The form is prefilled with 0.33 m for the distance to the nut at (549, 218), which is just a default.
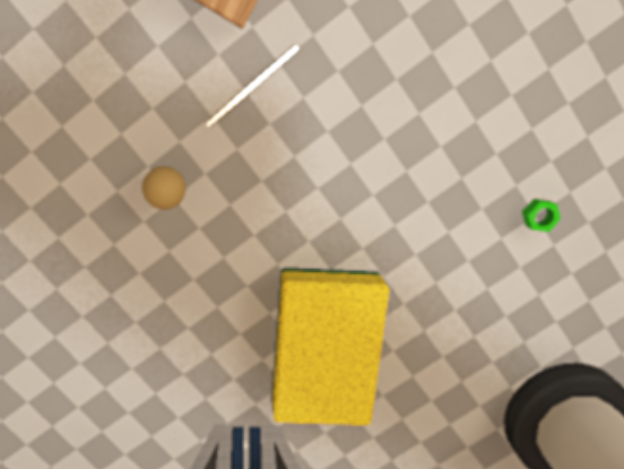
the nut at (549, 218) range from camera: 0.409 m
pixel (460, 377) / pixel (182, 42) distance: 0.301 m
